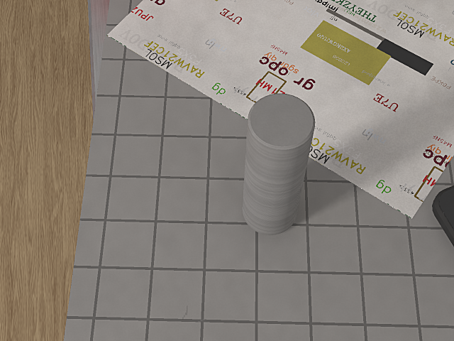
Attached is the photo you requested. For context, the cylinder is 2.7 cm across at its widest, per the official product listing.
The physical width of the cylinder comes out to 2.7 cm.
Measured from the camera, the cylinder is 31.2 cm away.
